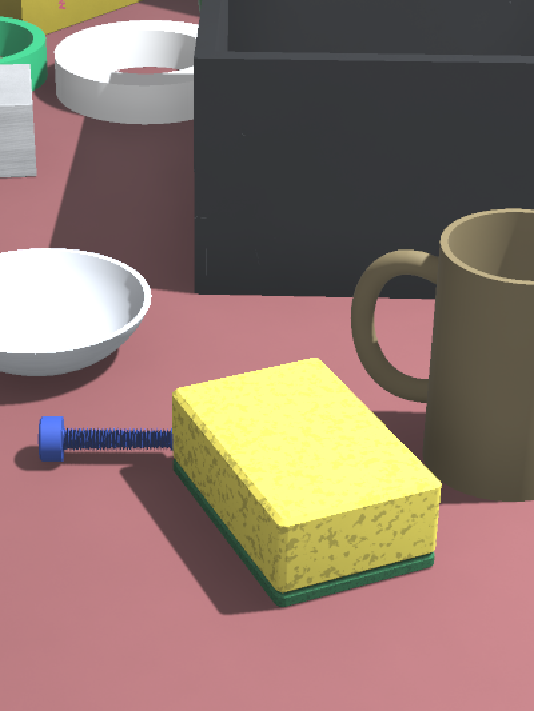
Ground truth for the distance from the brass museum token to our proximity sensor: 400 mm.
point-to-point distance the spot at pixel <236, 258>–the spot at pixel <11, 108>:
185 mm
